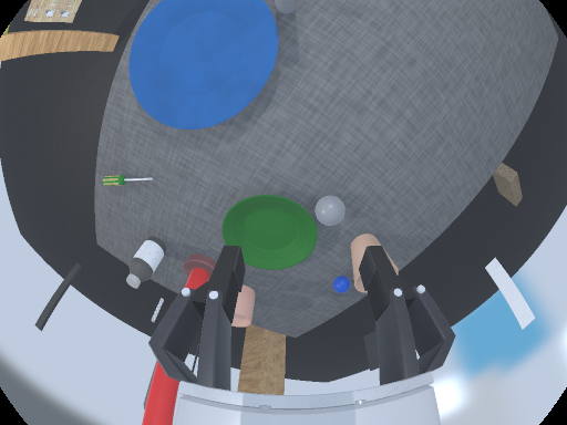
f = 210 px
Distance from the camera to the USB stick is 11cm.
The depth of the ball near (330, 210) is 30cm.
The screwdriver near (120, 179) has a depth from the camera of 31cm.
